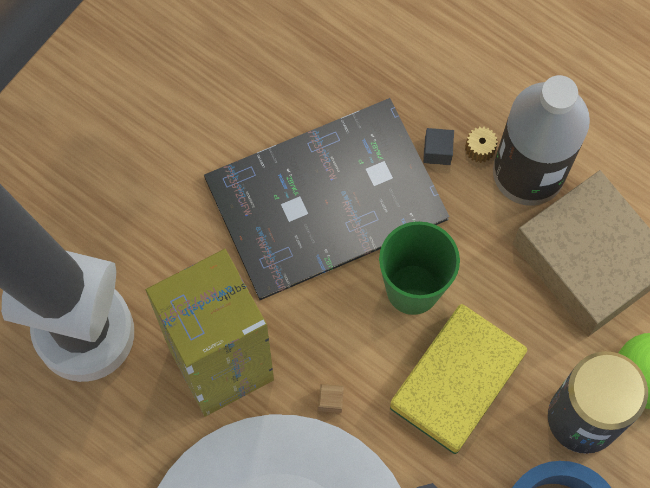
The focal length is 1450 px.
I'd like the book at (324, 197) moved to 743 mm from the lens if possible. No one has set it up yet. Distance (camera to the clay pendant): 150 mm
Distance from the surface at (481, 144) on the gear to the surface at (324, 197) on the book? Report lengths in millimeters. About 157 mm, straight-line.
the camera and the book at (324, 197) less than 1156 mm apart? No
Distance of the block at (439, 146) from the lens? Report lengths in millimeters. The block at (439, 146) sits about 1366 mm away.
